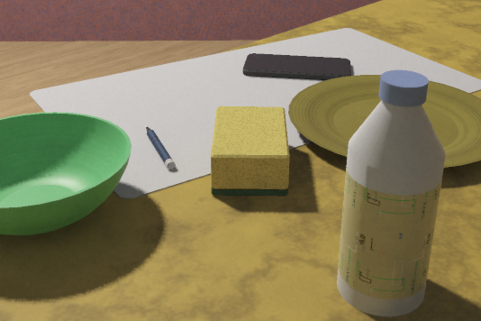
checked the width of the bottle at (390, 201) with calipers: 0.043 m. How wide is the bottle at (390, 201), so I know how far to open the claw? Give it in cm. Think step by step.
Actual span ≈ 4.3 cm (as stated)
Answer: 4.3 cm
